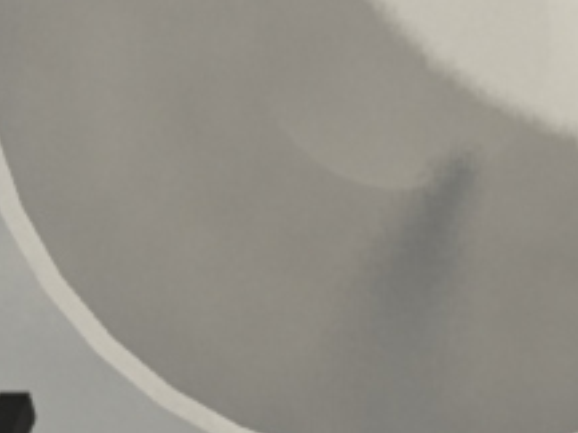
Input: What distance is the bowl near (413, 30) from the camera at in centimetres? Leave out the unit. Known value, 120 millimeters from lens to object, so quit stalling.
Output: 12
